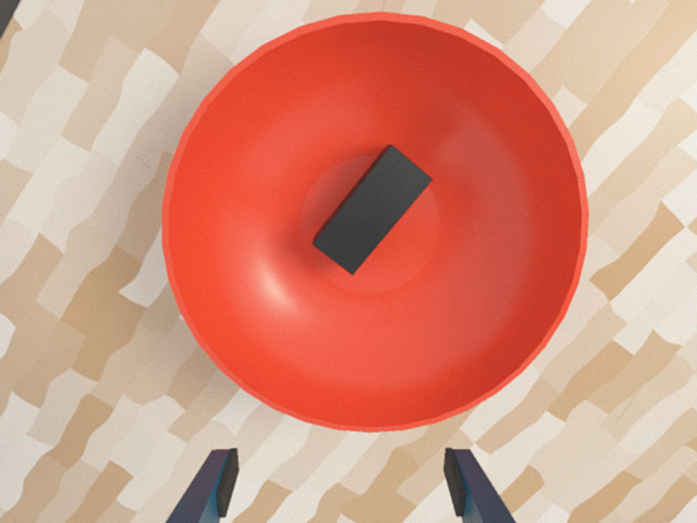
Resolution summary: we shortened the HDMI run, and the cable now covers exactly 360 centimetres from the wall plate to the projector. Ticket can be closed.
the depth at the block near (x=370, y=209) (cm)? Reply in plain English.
Measured from the camera, the block near (x=370, y=209) is 21.4 centimetres away.
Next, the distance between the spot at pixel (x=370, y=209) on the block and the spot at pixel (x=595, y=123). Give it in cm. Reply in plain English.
The 3D distance between the spot at pixel (x=370, y=209) on the block and the spot at pixel (x=595, y=123) comes to 12.6 centimetres.
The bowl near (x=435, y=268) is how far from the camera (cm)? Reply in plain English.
The distance from the camera to the bowl near (x=435, y=268) is 24.7 centimetres.
